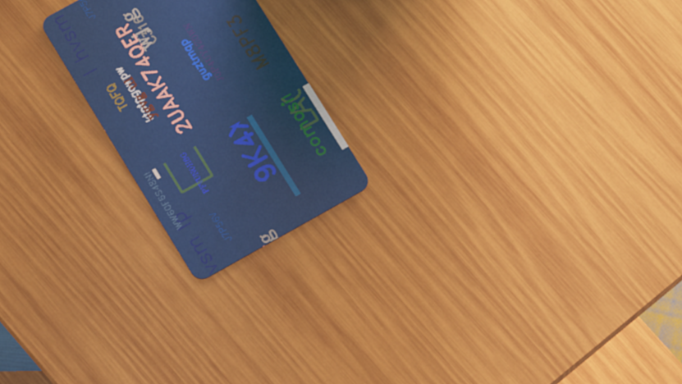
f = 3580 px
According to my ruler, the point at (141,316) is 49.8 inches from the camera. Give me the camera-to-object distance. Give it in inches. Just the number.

49.8

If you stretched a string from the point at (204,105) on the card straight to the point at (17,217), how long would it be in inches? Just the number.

3.1

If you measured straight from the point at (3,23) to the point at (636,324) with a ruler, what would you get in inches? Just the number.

18.6

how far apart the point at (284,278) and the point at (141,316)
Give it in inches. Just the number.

2.1

